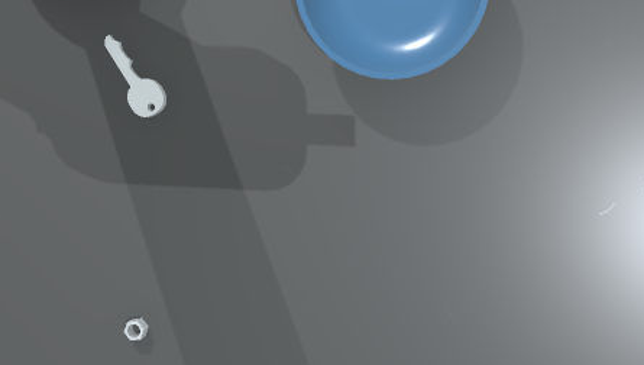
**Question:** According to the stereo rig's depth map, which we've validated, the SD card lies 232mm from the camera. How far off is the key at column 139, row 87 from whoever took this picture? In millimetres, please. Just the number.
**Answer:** 339

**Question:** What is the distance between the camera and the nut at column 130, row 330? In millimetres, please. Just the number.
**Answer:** 357

